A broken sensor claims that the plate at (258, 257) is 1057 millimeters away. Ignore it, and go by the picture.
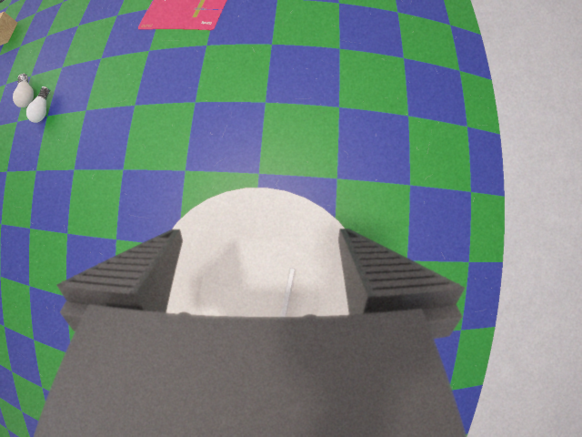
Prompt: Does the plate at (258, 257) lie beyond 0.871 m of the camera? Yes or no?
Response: No.

